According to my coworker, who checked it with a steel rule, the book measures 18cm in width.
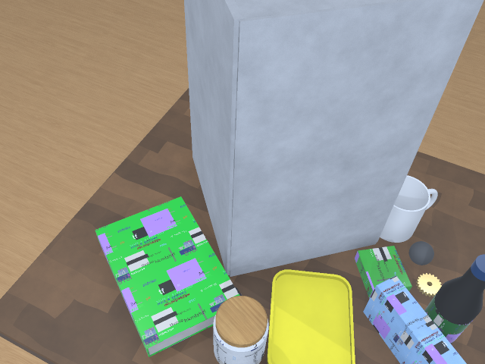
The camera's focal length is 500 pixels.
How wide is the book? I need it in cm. 18cm
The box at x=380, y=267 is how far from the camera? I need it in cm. 93.3cm
